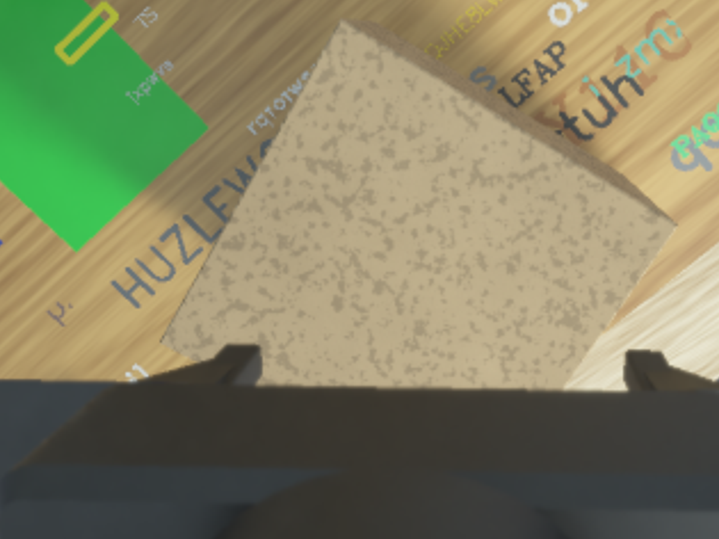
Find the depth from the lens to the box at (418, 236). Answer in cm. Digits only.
21.1
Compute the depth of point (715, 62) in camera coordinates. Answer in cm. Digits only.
24.2
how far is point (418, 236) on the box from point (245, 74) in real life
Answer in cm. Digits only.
12.2
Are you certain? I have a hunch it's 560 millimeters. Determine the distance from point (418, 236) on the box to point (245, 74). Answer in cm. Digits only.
12.2
